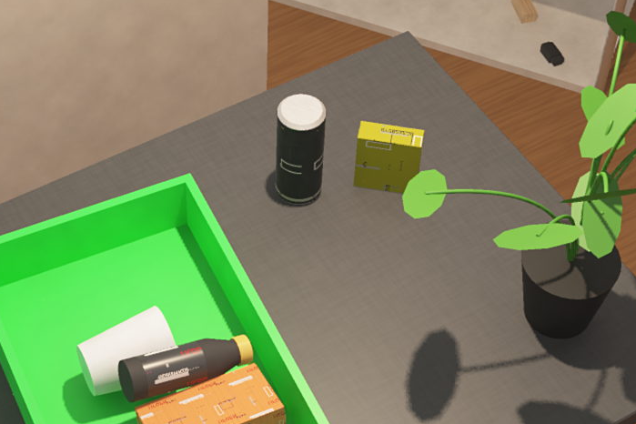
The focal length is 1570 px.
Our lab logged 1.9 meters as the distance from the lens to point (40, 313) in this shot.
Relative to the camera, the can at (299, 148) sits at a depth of 1.94 meters.
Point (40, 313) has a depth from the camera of 1.9 meters.
